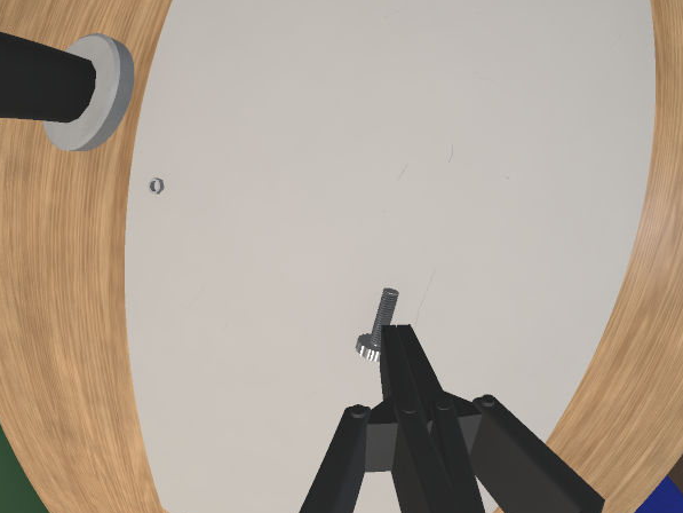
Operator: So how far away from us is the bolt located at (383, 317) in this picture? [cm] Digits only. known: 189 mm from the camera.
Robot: 18.9
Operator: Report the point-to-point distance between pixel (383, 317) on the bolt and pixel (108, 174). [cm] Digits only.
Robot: 21.7
